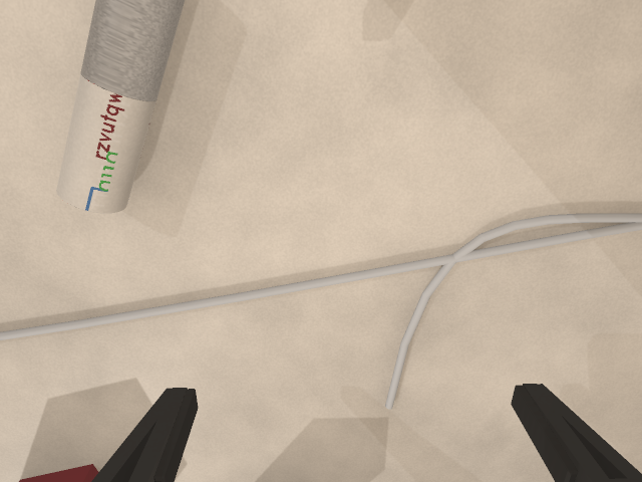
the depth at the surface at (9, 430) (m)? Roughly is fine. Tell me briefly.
The surface at (9, 430) sits 0.17 m from the camera.

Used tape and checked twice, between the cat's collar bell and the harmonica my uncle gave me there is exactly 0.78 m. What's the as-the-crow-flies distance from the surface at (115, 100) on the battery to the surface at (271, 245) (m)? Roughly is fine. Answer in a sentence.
Between the surface at (115, 100) on the battery and the surface at (271, 245), the distance is 0.06 m.

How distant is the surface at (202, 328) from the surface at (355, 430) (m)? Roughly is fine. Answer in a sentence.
A straight line from the surface at (355, 430) to the surface at (202, 328) would be 0.08 m long.

